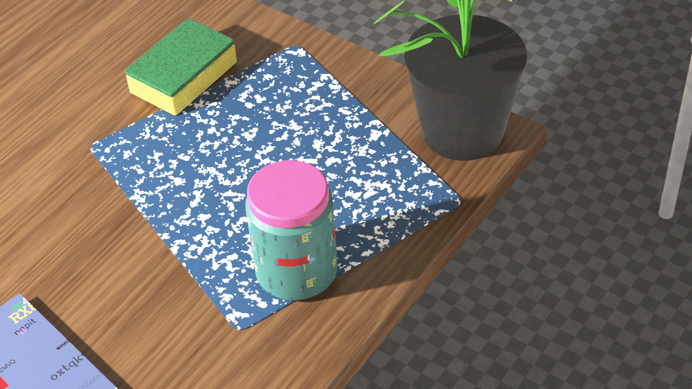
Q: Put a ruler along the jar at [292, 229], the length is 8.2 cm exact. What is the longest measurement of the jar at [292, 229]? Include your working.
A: Real size ≈ 8.2 cm (from the question)
So the length is 8.2 cm.
